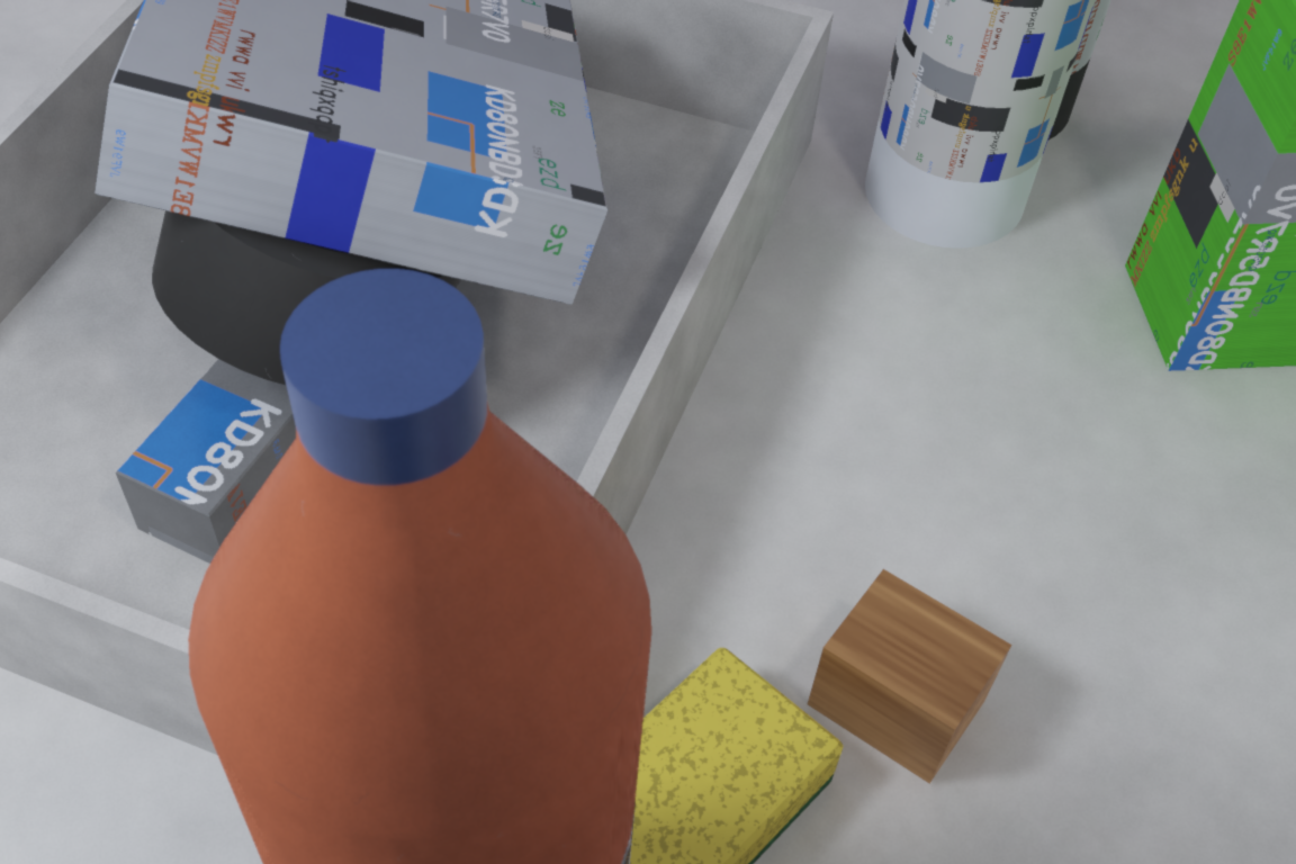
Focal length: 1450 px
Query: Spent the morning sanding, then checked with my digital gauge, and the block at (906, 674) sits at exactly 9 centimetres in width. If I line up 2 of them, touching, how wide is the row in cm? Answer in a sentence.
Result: It works out to 18 centimetres.
